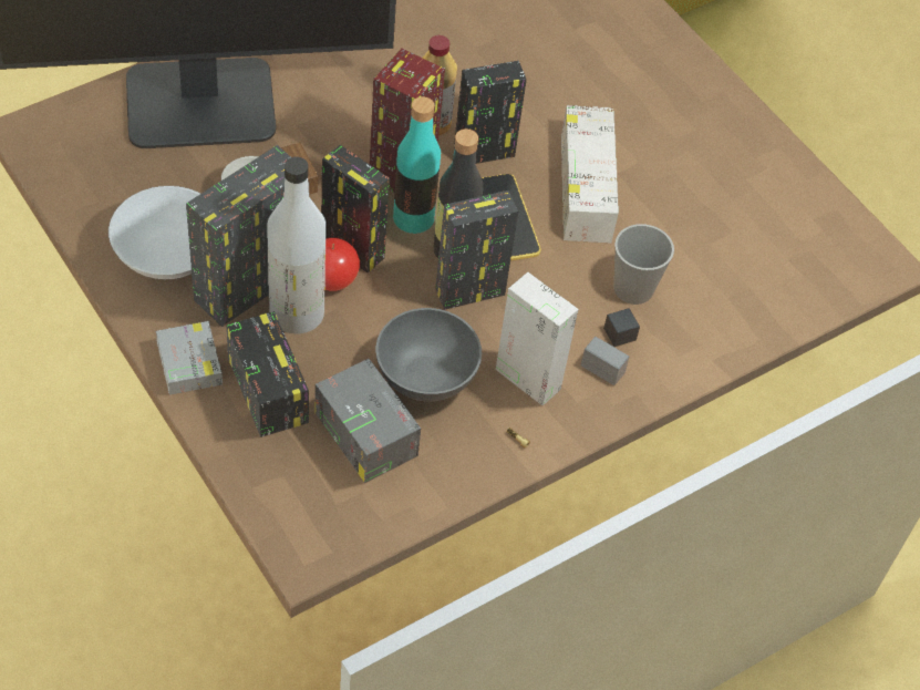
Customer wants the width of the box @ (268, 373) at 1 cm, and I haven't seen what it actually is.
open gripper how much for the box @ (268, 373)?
8 cm
